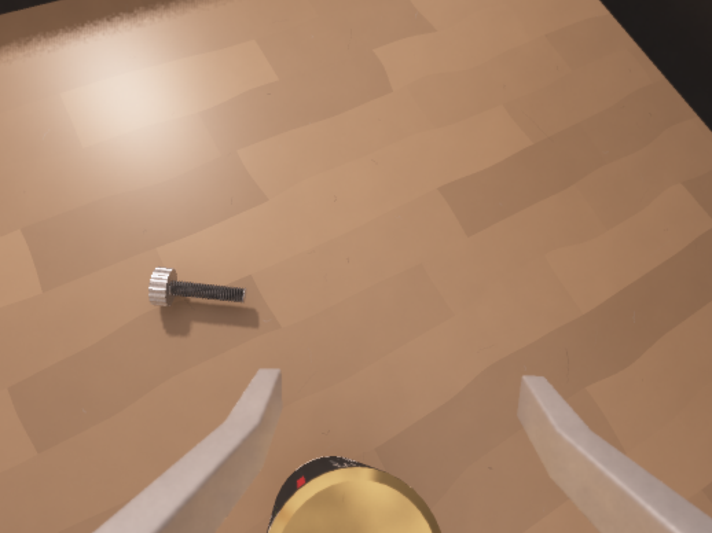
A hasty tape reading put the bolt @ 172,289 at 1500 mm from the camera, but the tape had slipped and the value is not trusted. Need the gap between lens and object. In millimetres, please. Roughly 288 mm
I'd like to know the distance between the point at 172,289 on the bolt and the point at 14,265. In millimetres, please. Roughly 102 mm
